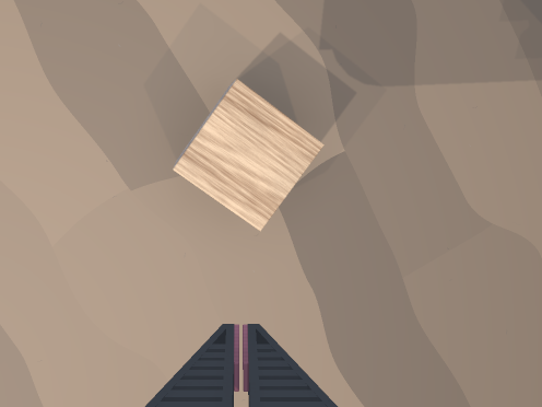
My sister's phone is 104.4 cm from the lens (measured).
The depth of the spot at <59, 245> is 30.1 cm.
